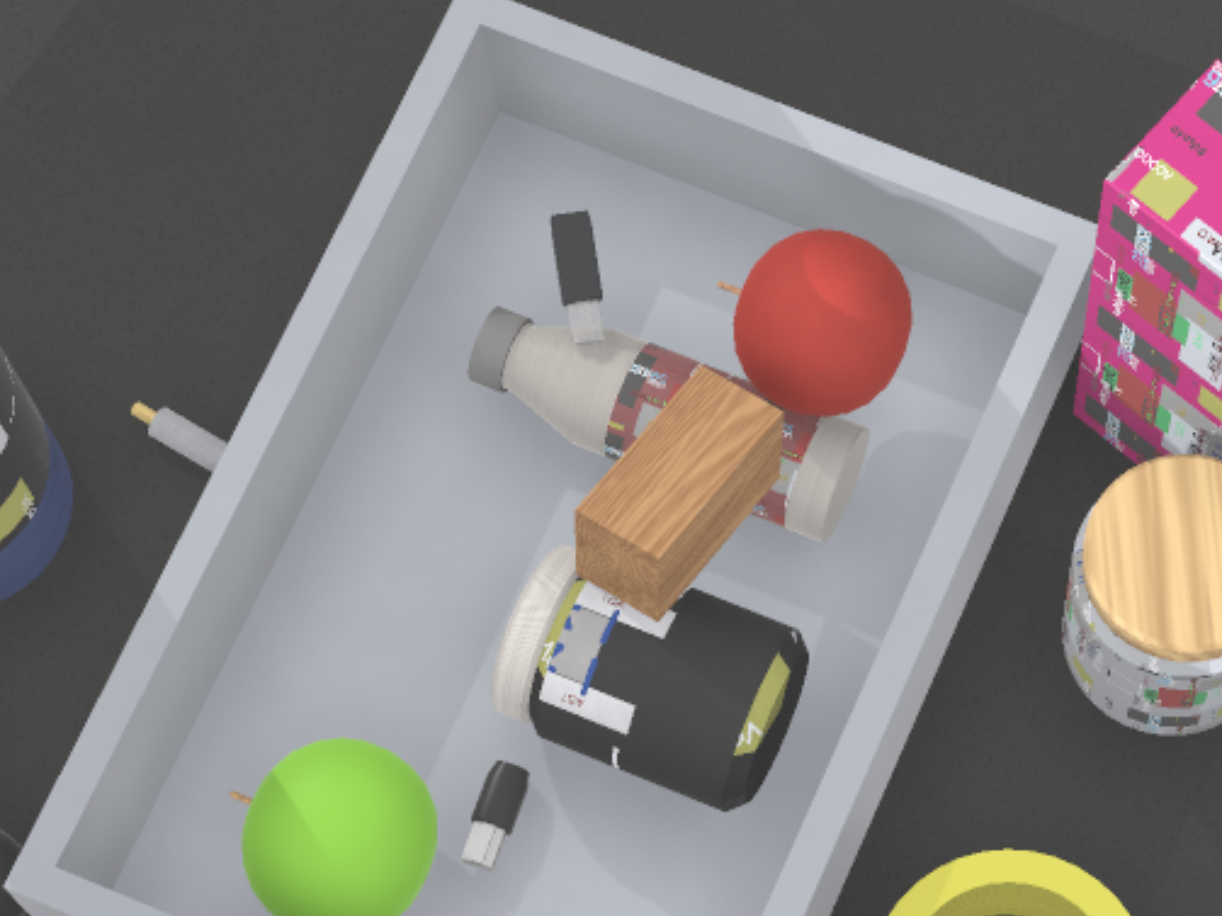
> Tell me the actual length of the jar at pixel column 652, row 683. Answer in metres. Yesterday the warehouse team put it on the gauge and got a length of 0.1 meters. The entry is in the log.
0.1 meters
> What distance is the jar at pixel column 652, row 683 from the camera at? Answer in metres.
1.22 meters
